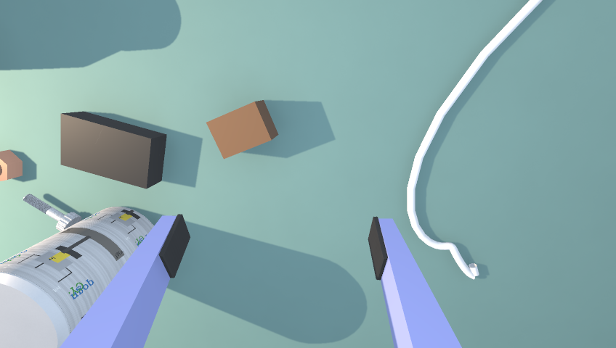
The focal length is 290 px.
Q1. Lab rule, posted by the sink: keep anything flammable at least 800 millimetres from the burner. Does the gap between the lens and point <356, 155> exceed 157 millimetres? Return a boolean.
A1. true

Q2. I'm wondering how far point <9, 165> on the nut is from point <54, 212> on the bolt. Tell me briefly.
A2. Straight-line distance, point <54, 212> on the bolt to point <9, 165> on the nut: 55 millimetres.

